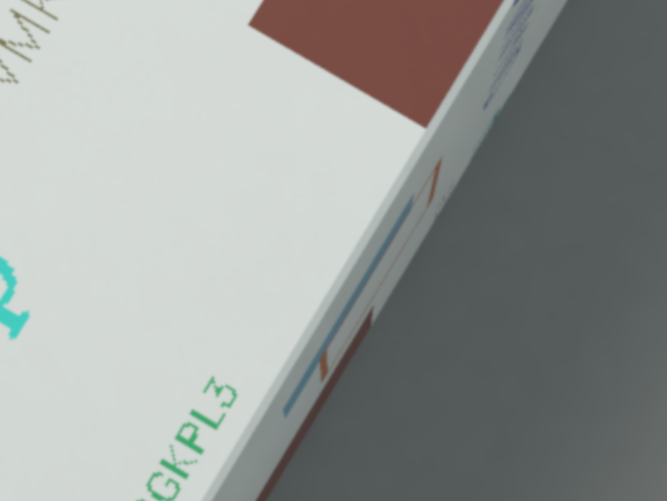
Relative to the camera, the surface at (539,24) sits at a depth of 0.27 m.
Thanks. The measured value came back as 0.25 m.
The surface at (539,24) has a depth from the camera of 0.25 m.
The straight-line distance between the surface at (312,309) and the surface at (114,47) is 0.03 m.
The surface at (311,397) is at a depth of 0.24 m.
